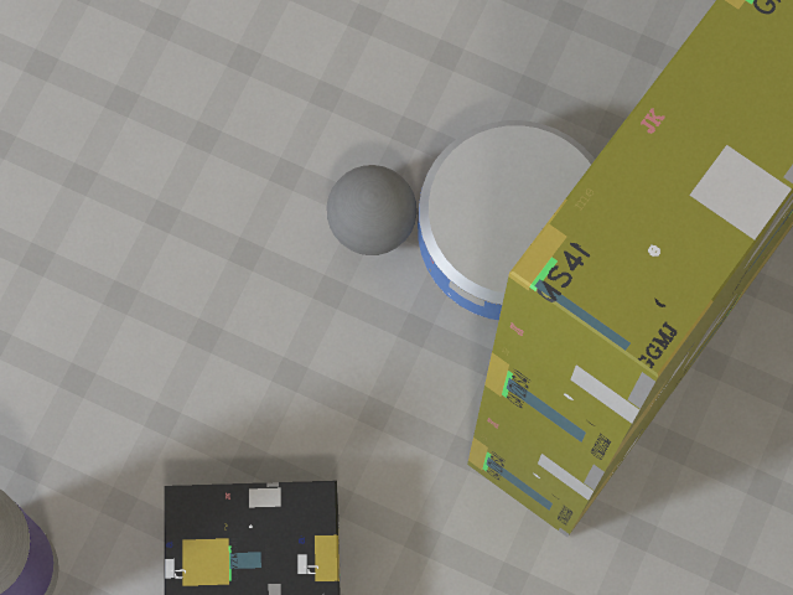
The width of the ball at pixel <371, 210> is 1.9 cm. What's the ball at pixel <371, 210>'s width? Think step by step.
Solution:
Physical span = 1.9 cm (your figure)
There's nothing to calculate: the width is 1.9 cm.
